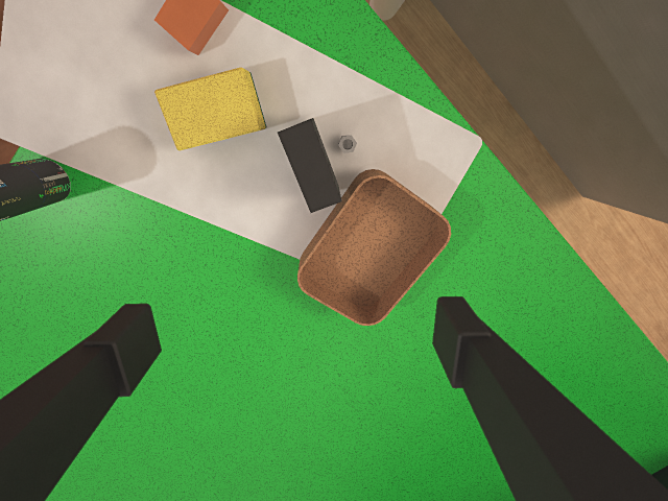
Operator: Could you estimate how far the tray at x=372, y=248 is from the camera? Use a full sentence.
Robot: Along the camera's viewing axis, the tray at x=372, y=248 is 46.4 centimeters out.
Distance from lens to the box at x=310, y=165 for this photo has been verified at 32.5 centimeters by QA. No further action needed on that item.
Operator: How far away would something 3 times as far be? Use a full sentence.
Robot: It works out to 97.5 centimeters.
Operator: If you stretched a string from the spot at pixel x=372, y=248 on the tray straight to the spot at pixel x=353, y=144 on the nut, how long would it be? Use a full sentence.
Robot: A string stretched from the spot at pixel x=372, y=248 on the tray to the spot at pixel x=353, y=144 on the nut would measure 13.3 centimeters.
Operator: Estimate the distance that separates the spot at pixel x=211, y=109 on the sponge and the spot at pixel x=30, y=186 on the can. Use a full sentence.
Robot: The spot at pixel x=211, y=109 on the sponge and the spot at pixel x=30, y=186 on the can are 20 centimeters apart.
